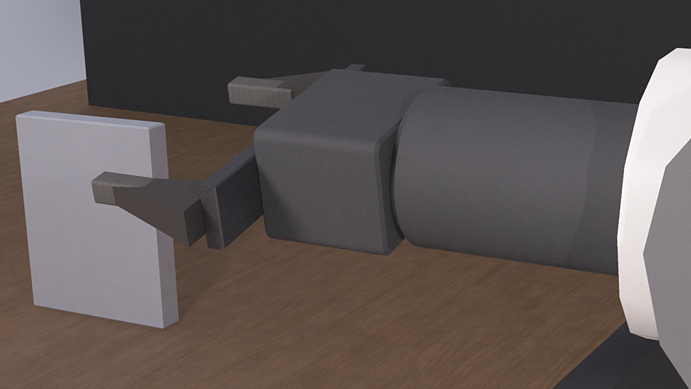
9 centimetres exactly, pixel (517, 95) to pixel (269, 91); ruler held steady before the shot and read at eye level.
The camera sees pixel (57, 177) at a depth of 254 centimetres.
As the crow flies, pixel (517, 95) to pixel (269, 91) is 9 centimetres.
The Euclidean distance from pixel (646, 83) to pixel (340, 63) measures 87 centimetres.
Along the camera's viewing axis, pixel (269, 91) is 41 centimetres out.
